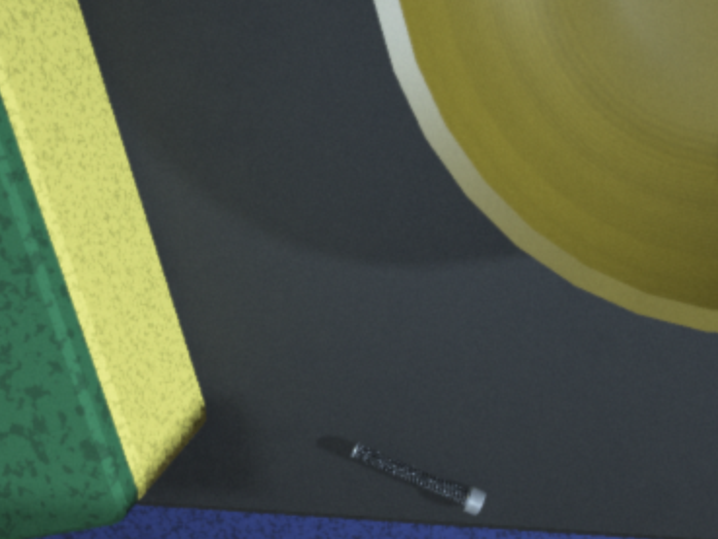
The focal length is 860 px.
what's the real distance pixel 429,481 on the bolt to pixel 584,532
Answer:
A straight line from pixel 429,481 on the bolt to pixel 584,532 would be 30 mm long.
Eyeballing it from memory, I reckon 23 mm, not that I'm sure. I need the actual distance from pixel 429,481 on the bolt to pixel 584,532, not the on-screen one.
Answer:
Going straight from pixel 429,481 on the bolt to pixel 584,532 covers 30 mm.
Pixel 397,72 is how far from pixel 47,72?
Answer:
Straight-line distance, pixel 47,72 to pixel 397,72: 51 mm.
